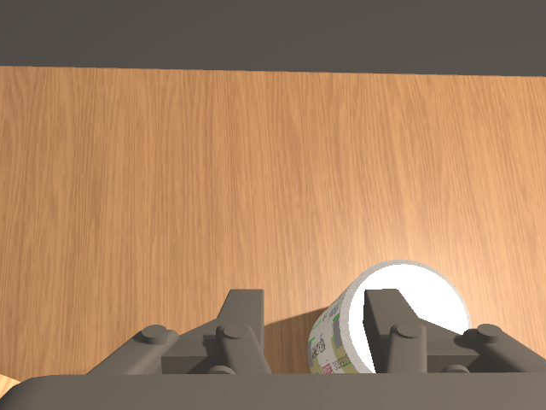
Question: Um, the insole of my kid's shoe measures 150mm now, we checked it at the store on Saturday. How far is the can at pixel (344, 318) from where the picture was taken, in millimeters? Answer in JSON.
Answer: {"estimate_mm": 348}

